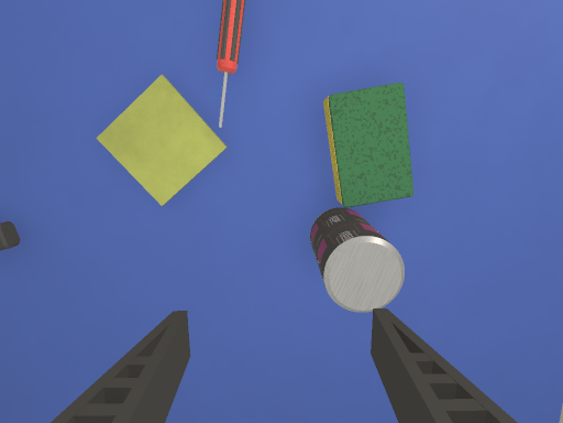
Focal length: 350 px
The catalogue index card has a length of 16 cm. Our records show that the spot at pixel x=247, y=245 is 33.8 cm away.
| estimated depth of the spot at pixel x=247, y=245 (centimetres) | 33.8 |
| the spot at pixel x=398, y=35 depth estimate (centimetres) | 30.1 |
